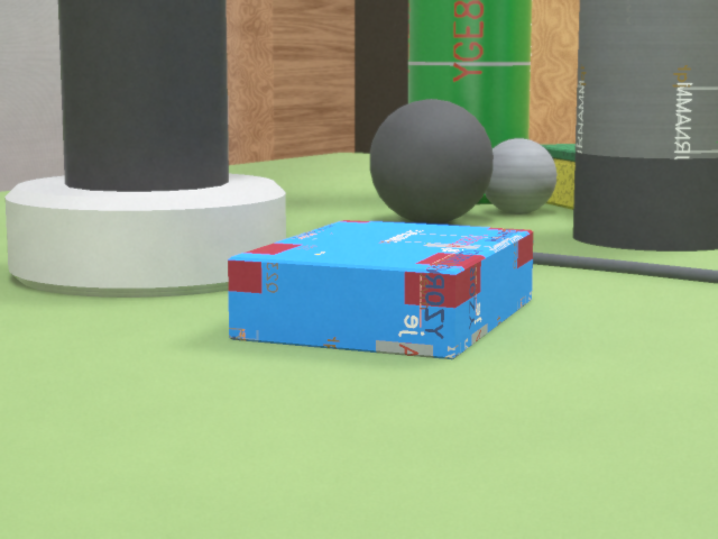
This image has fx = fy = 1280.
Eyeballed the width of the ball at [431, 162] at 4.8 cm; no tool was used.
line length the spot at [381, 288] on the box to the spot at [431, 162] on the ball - 25.1 cm
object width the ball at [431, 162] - 6 cm
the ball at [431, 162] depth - 60.3 cm
